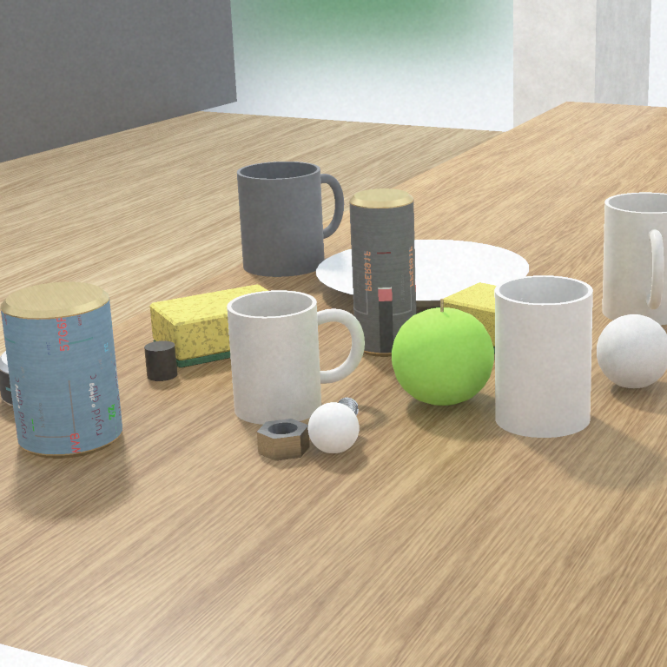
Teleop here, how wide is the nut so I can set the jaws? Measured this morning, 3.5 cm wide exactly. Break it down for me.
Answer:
Physical span = 3.5 cm (given)
Answer: 3.5 cm
